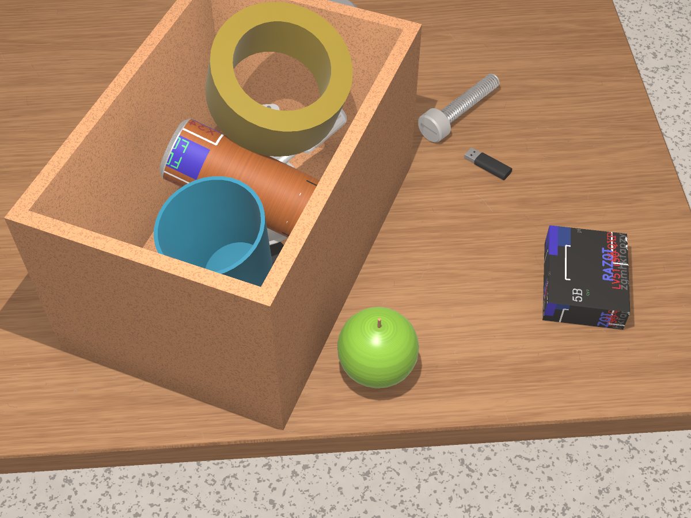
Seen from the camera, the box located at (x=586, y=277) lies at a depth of 81.3 cm.
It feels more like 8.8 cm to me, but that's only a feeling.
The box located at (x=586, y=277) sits 81.3 cm from the camera.
